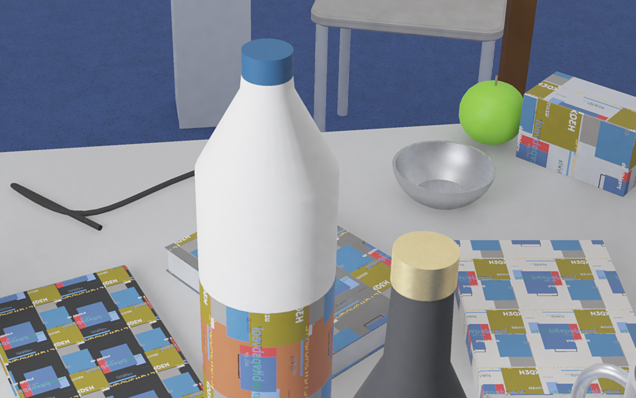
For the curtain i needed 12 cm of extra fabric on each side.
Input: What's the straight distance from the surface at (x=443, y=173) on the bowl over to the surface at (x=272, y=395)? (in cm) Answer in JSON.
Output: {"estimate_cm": 45.1}
